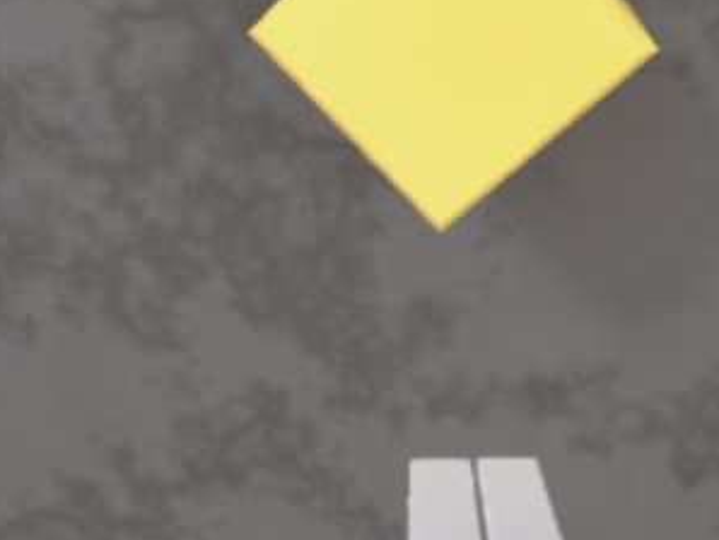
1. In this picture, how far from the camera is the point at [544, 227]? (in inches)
10.2 inches.
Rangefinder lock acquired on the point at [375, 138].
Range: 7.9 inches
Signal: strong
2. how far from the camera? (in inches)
7.9 inches.
